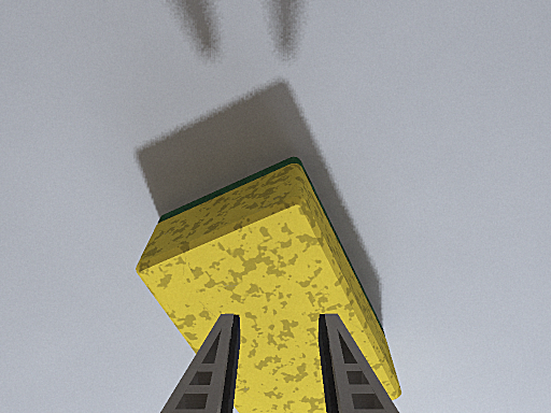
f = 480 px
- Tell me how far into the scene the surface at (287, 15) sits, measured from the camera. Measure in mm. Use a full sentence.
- The range from the camera to the surface at (287, 15) is 161 millimetres.
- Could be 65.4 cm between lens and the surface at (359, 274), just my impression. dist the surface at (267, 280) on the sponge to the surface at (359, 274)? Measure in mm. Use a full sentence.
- Between the surface at (267, 280) on the sponge and the surface at (359, 274), the distance is 60 millimetres.
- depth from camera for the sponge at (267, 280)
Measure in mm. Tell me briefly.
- The sponge at (267, 280) sits 161 millimetres from the camera.
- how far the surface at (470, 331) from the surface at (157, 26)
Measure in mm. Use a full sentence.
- The Euclidean distance from the surface at (470, 331) to the surface at (157, 26) measures 186 millimetres.
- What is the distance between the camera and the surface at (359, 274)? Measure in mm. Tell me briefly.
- The depth of the surface at (359, 274) is 207 millimetres.
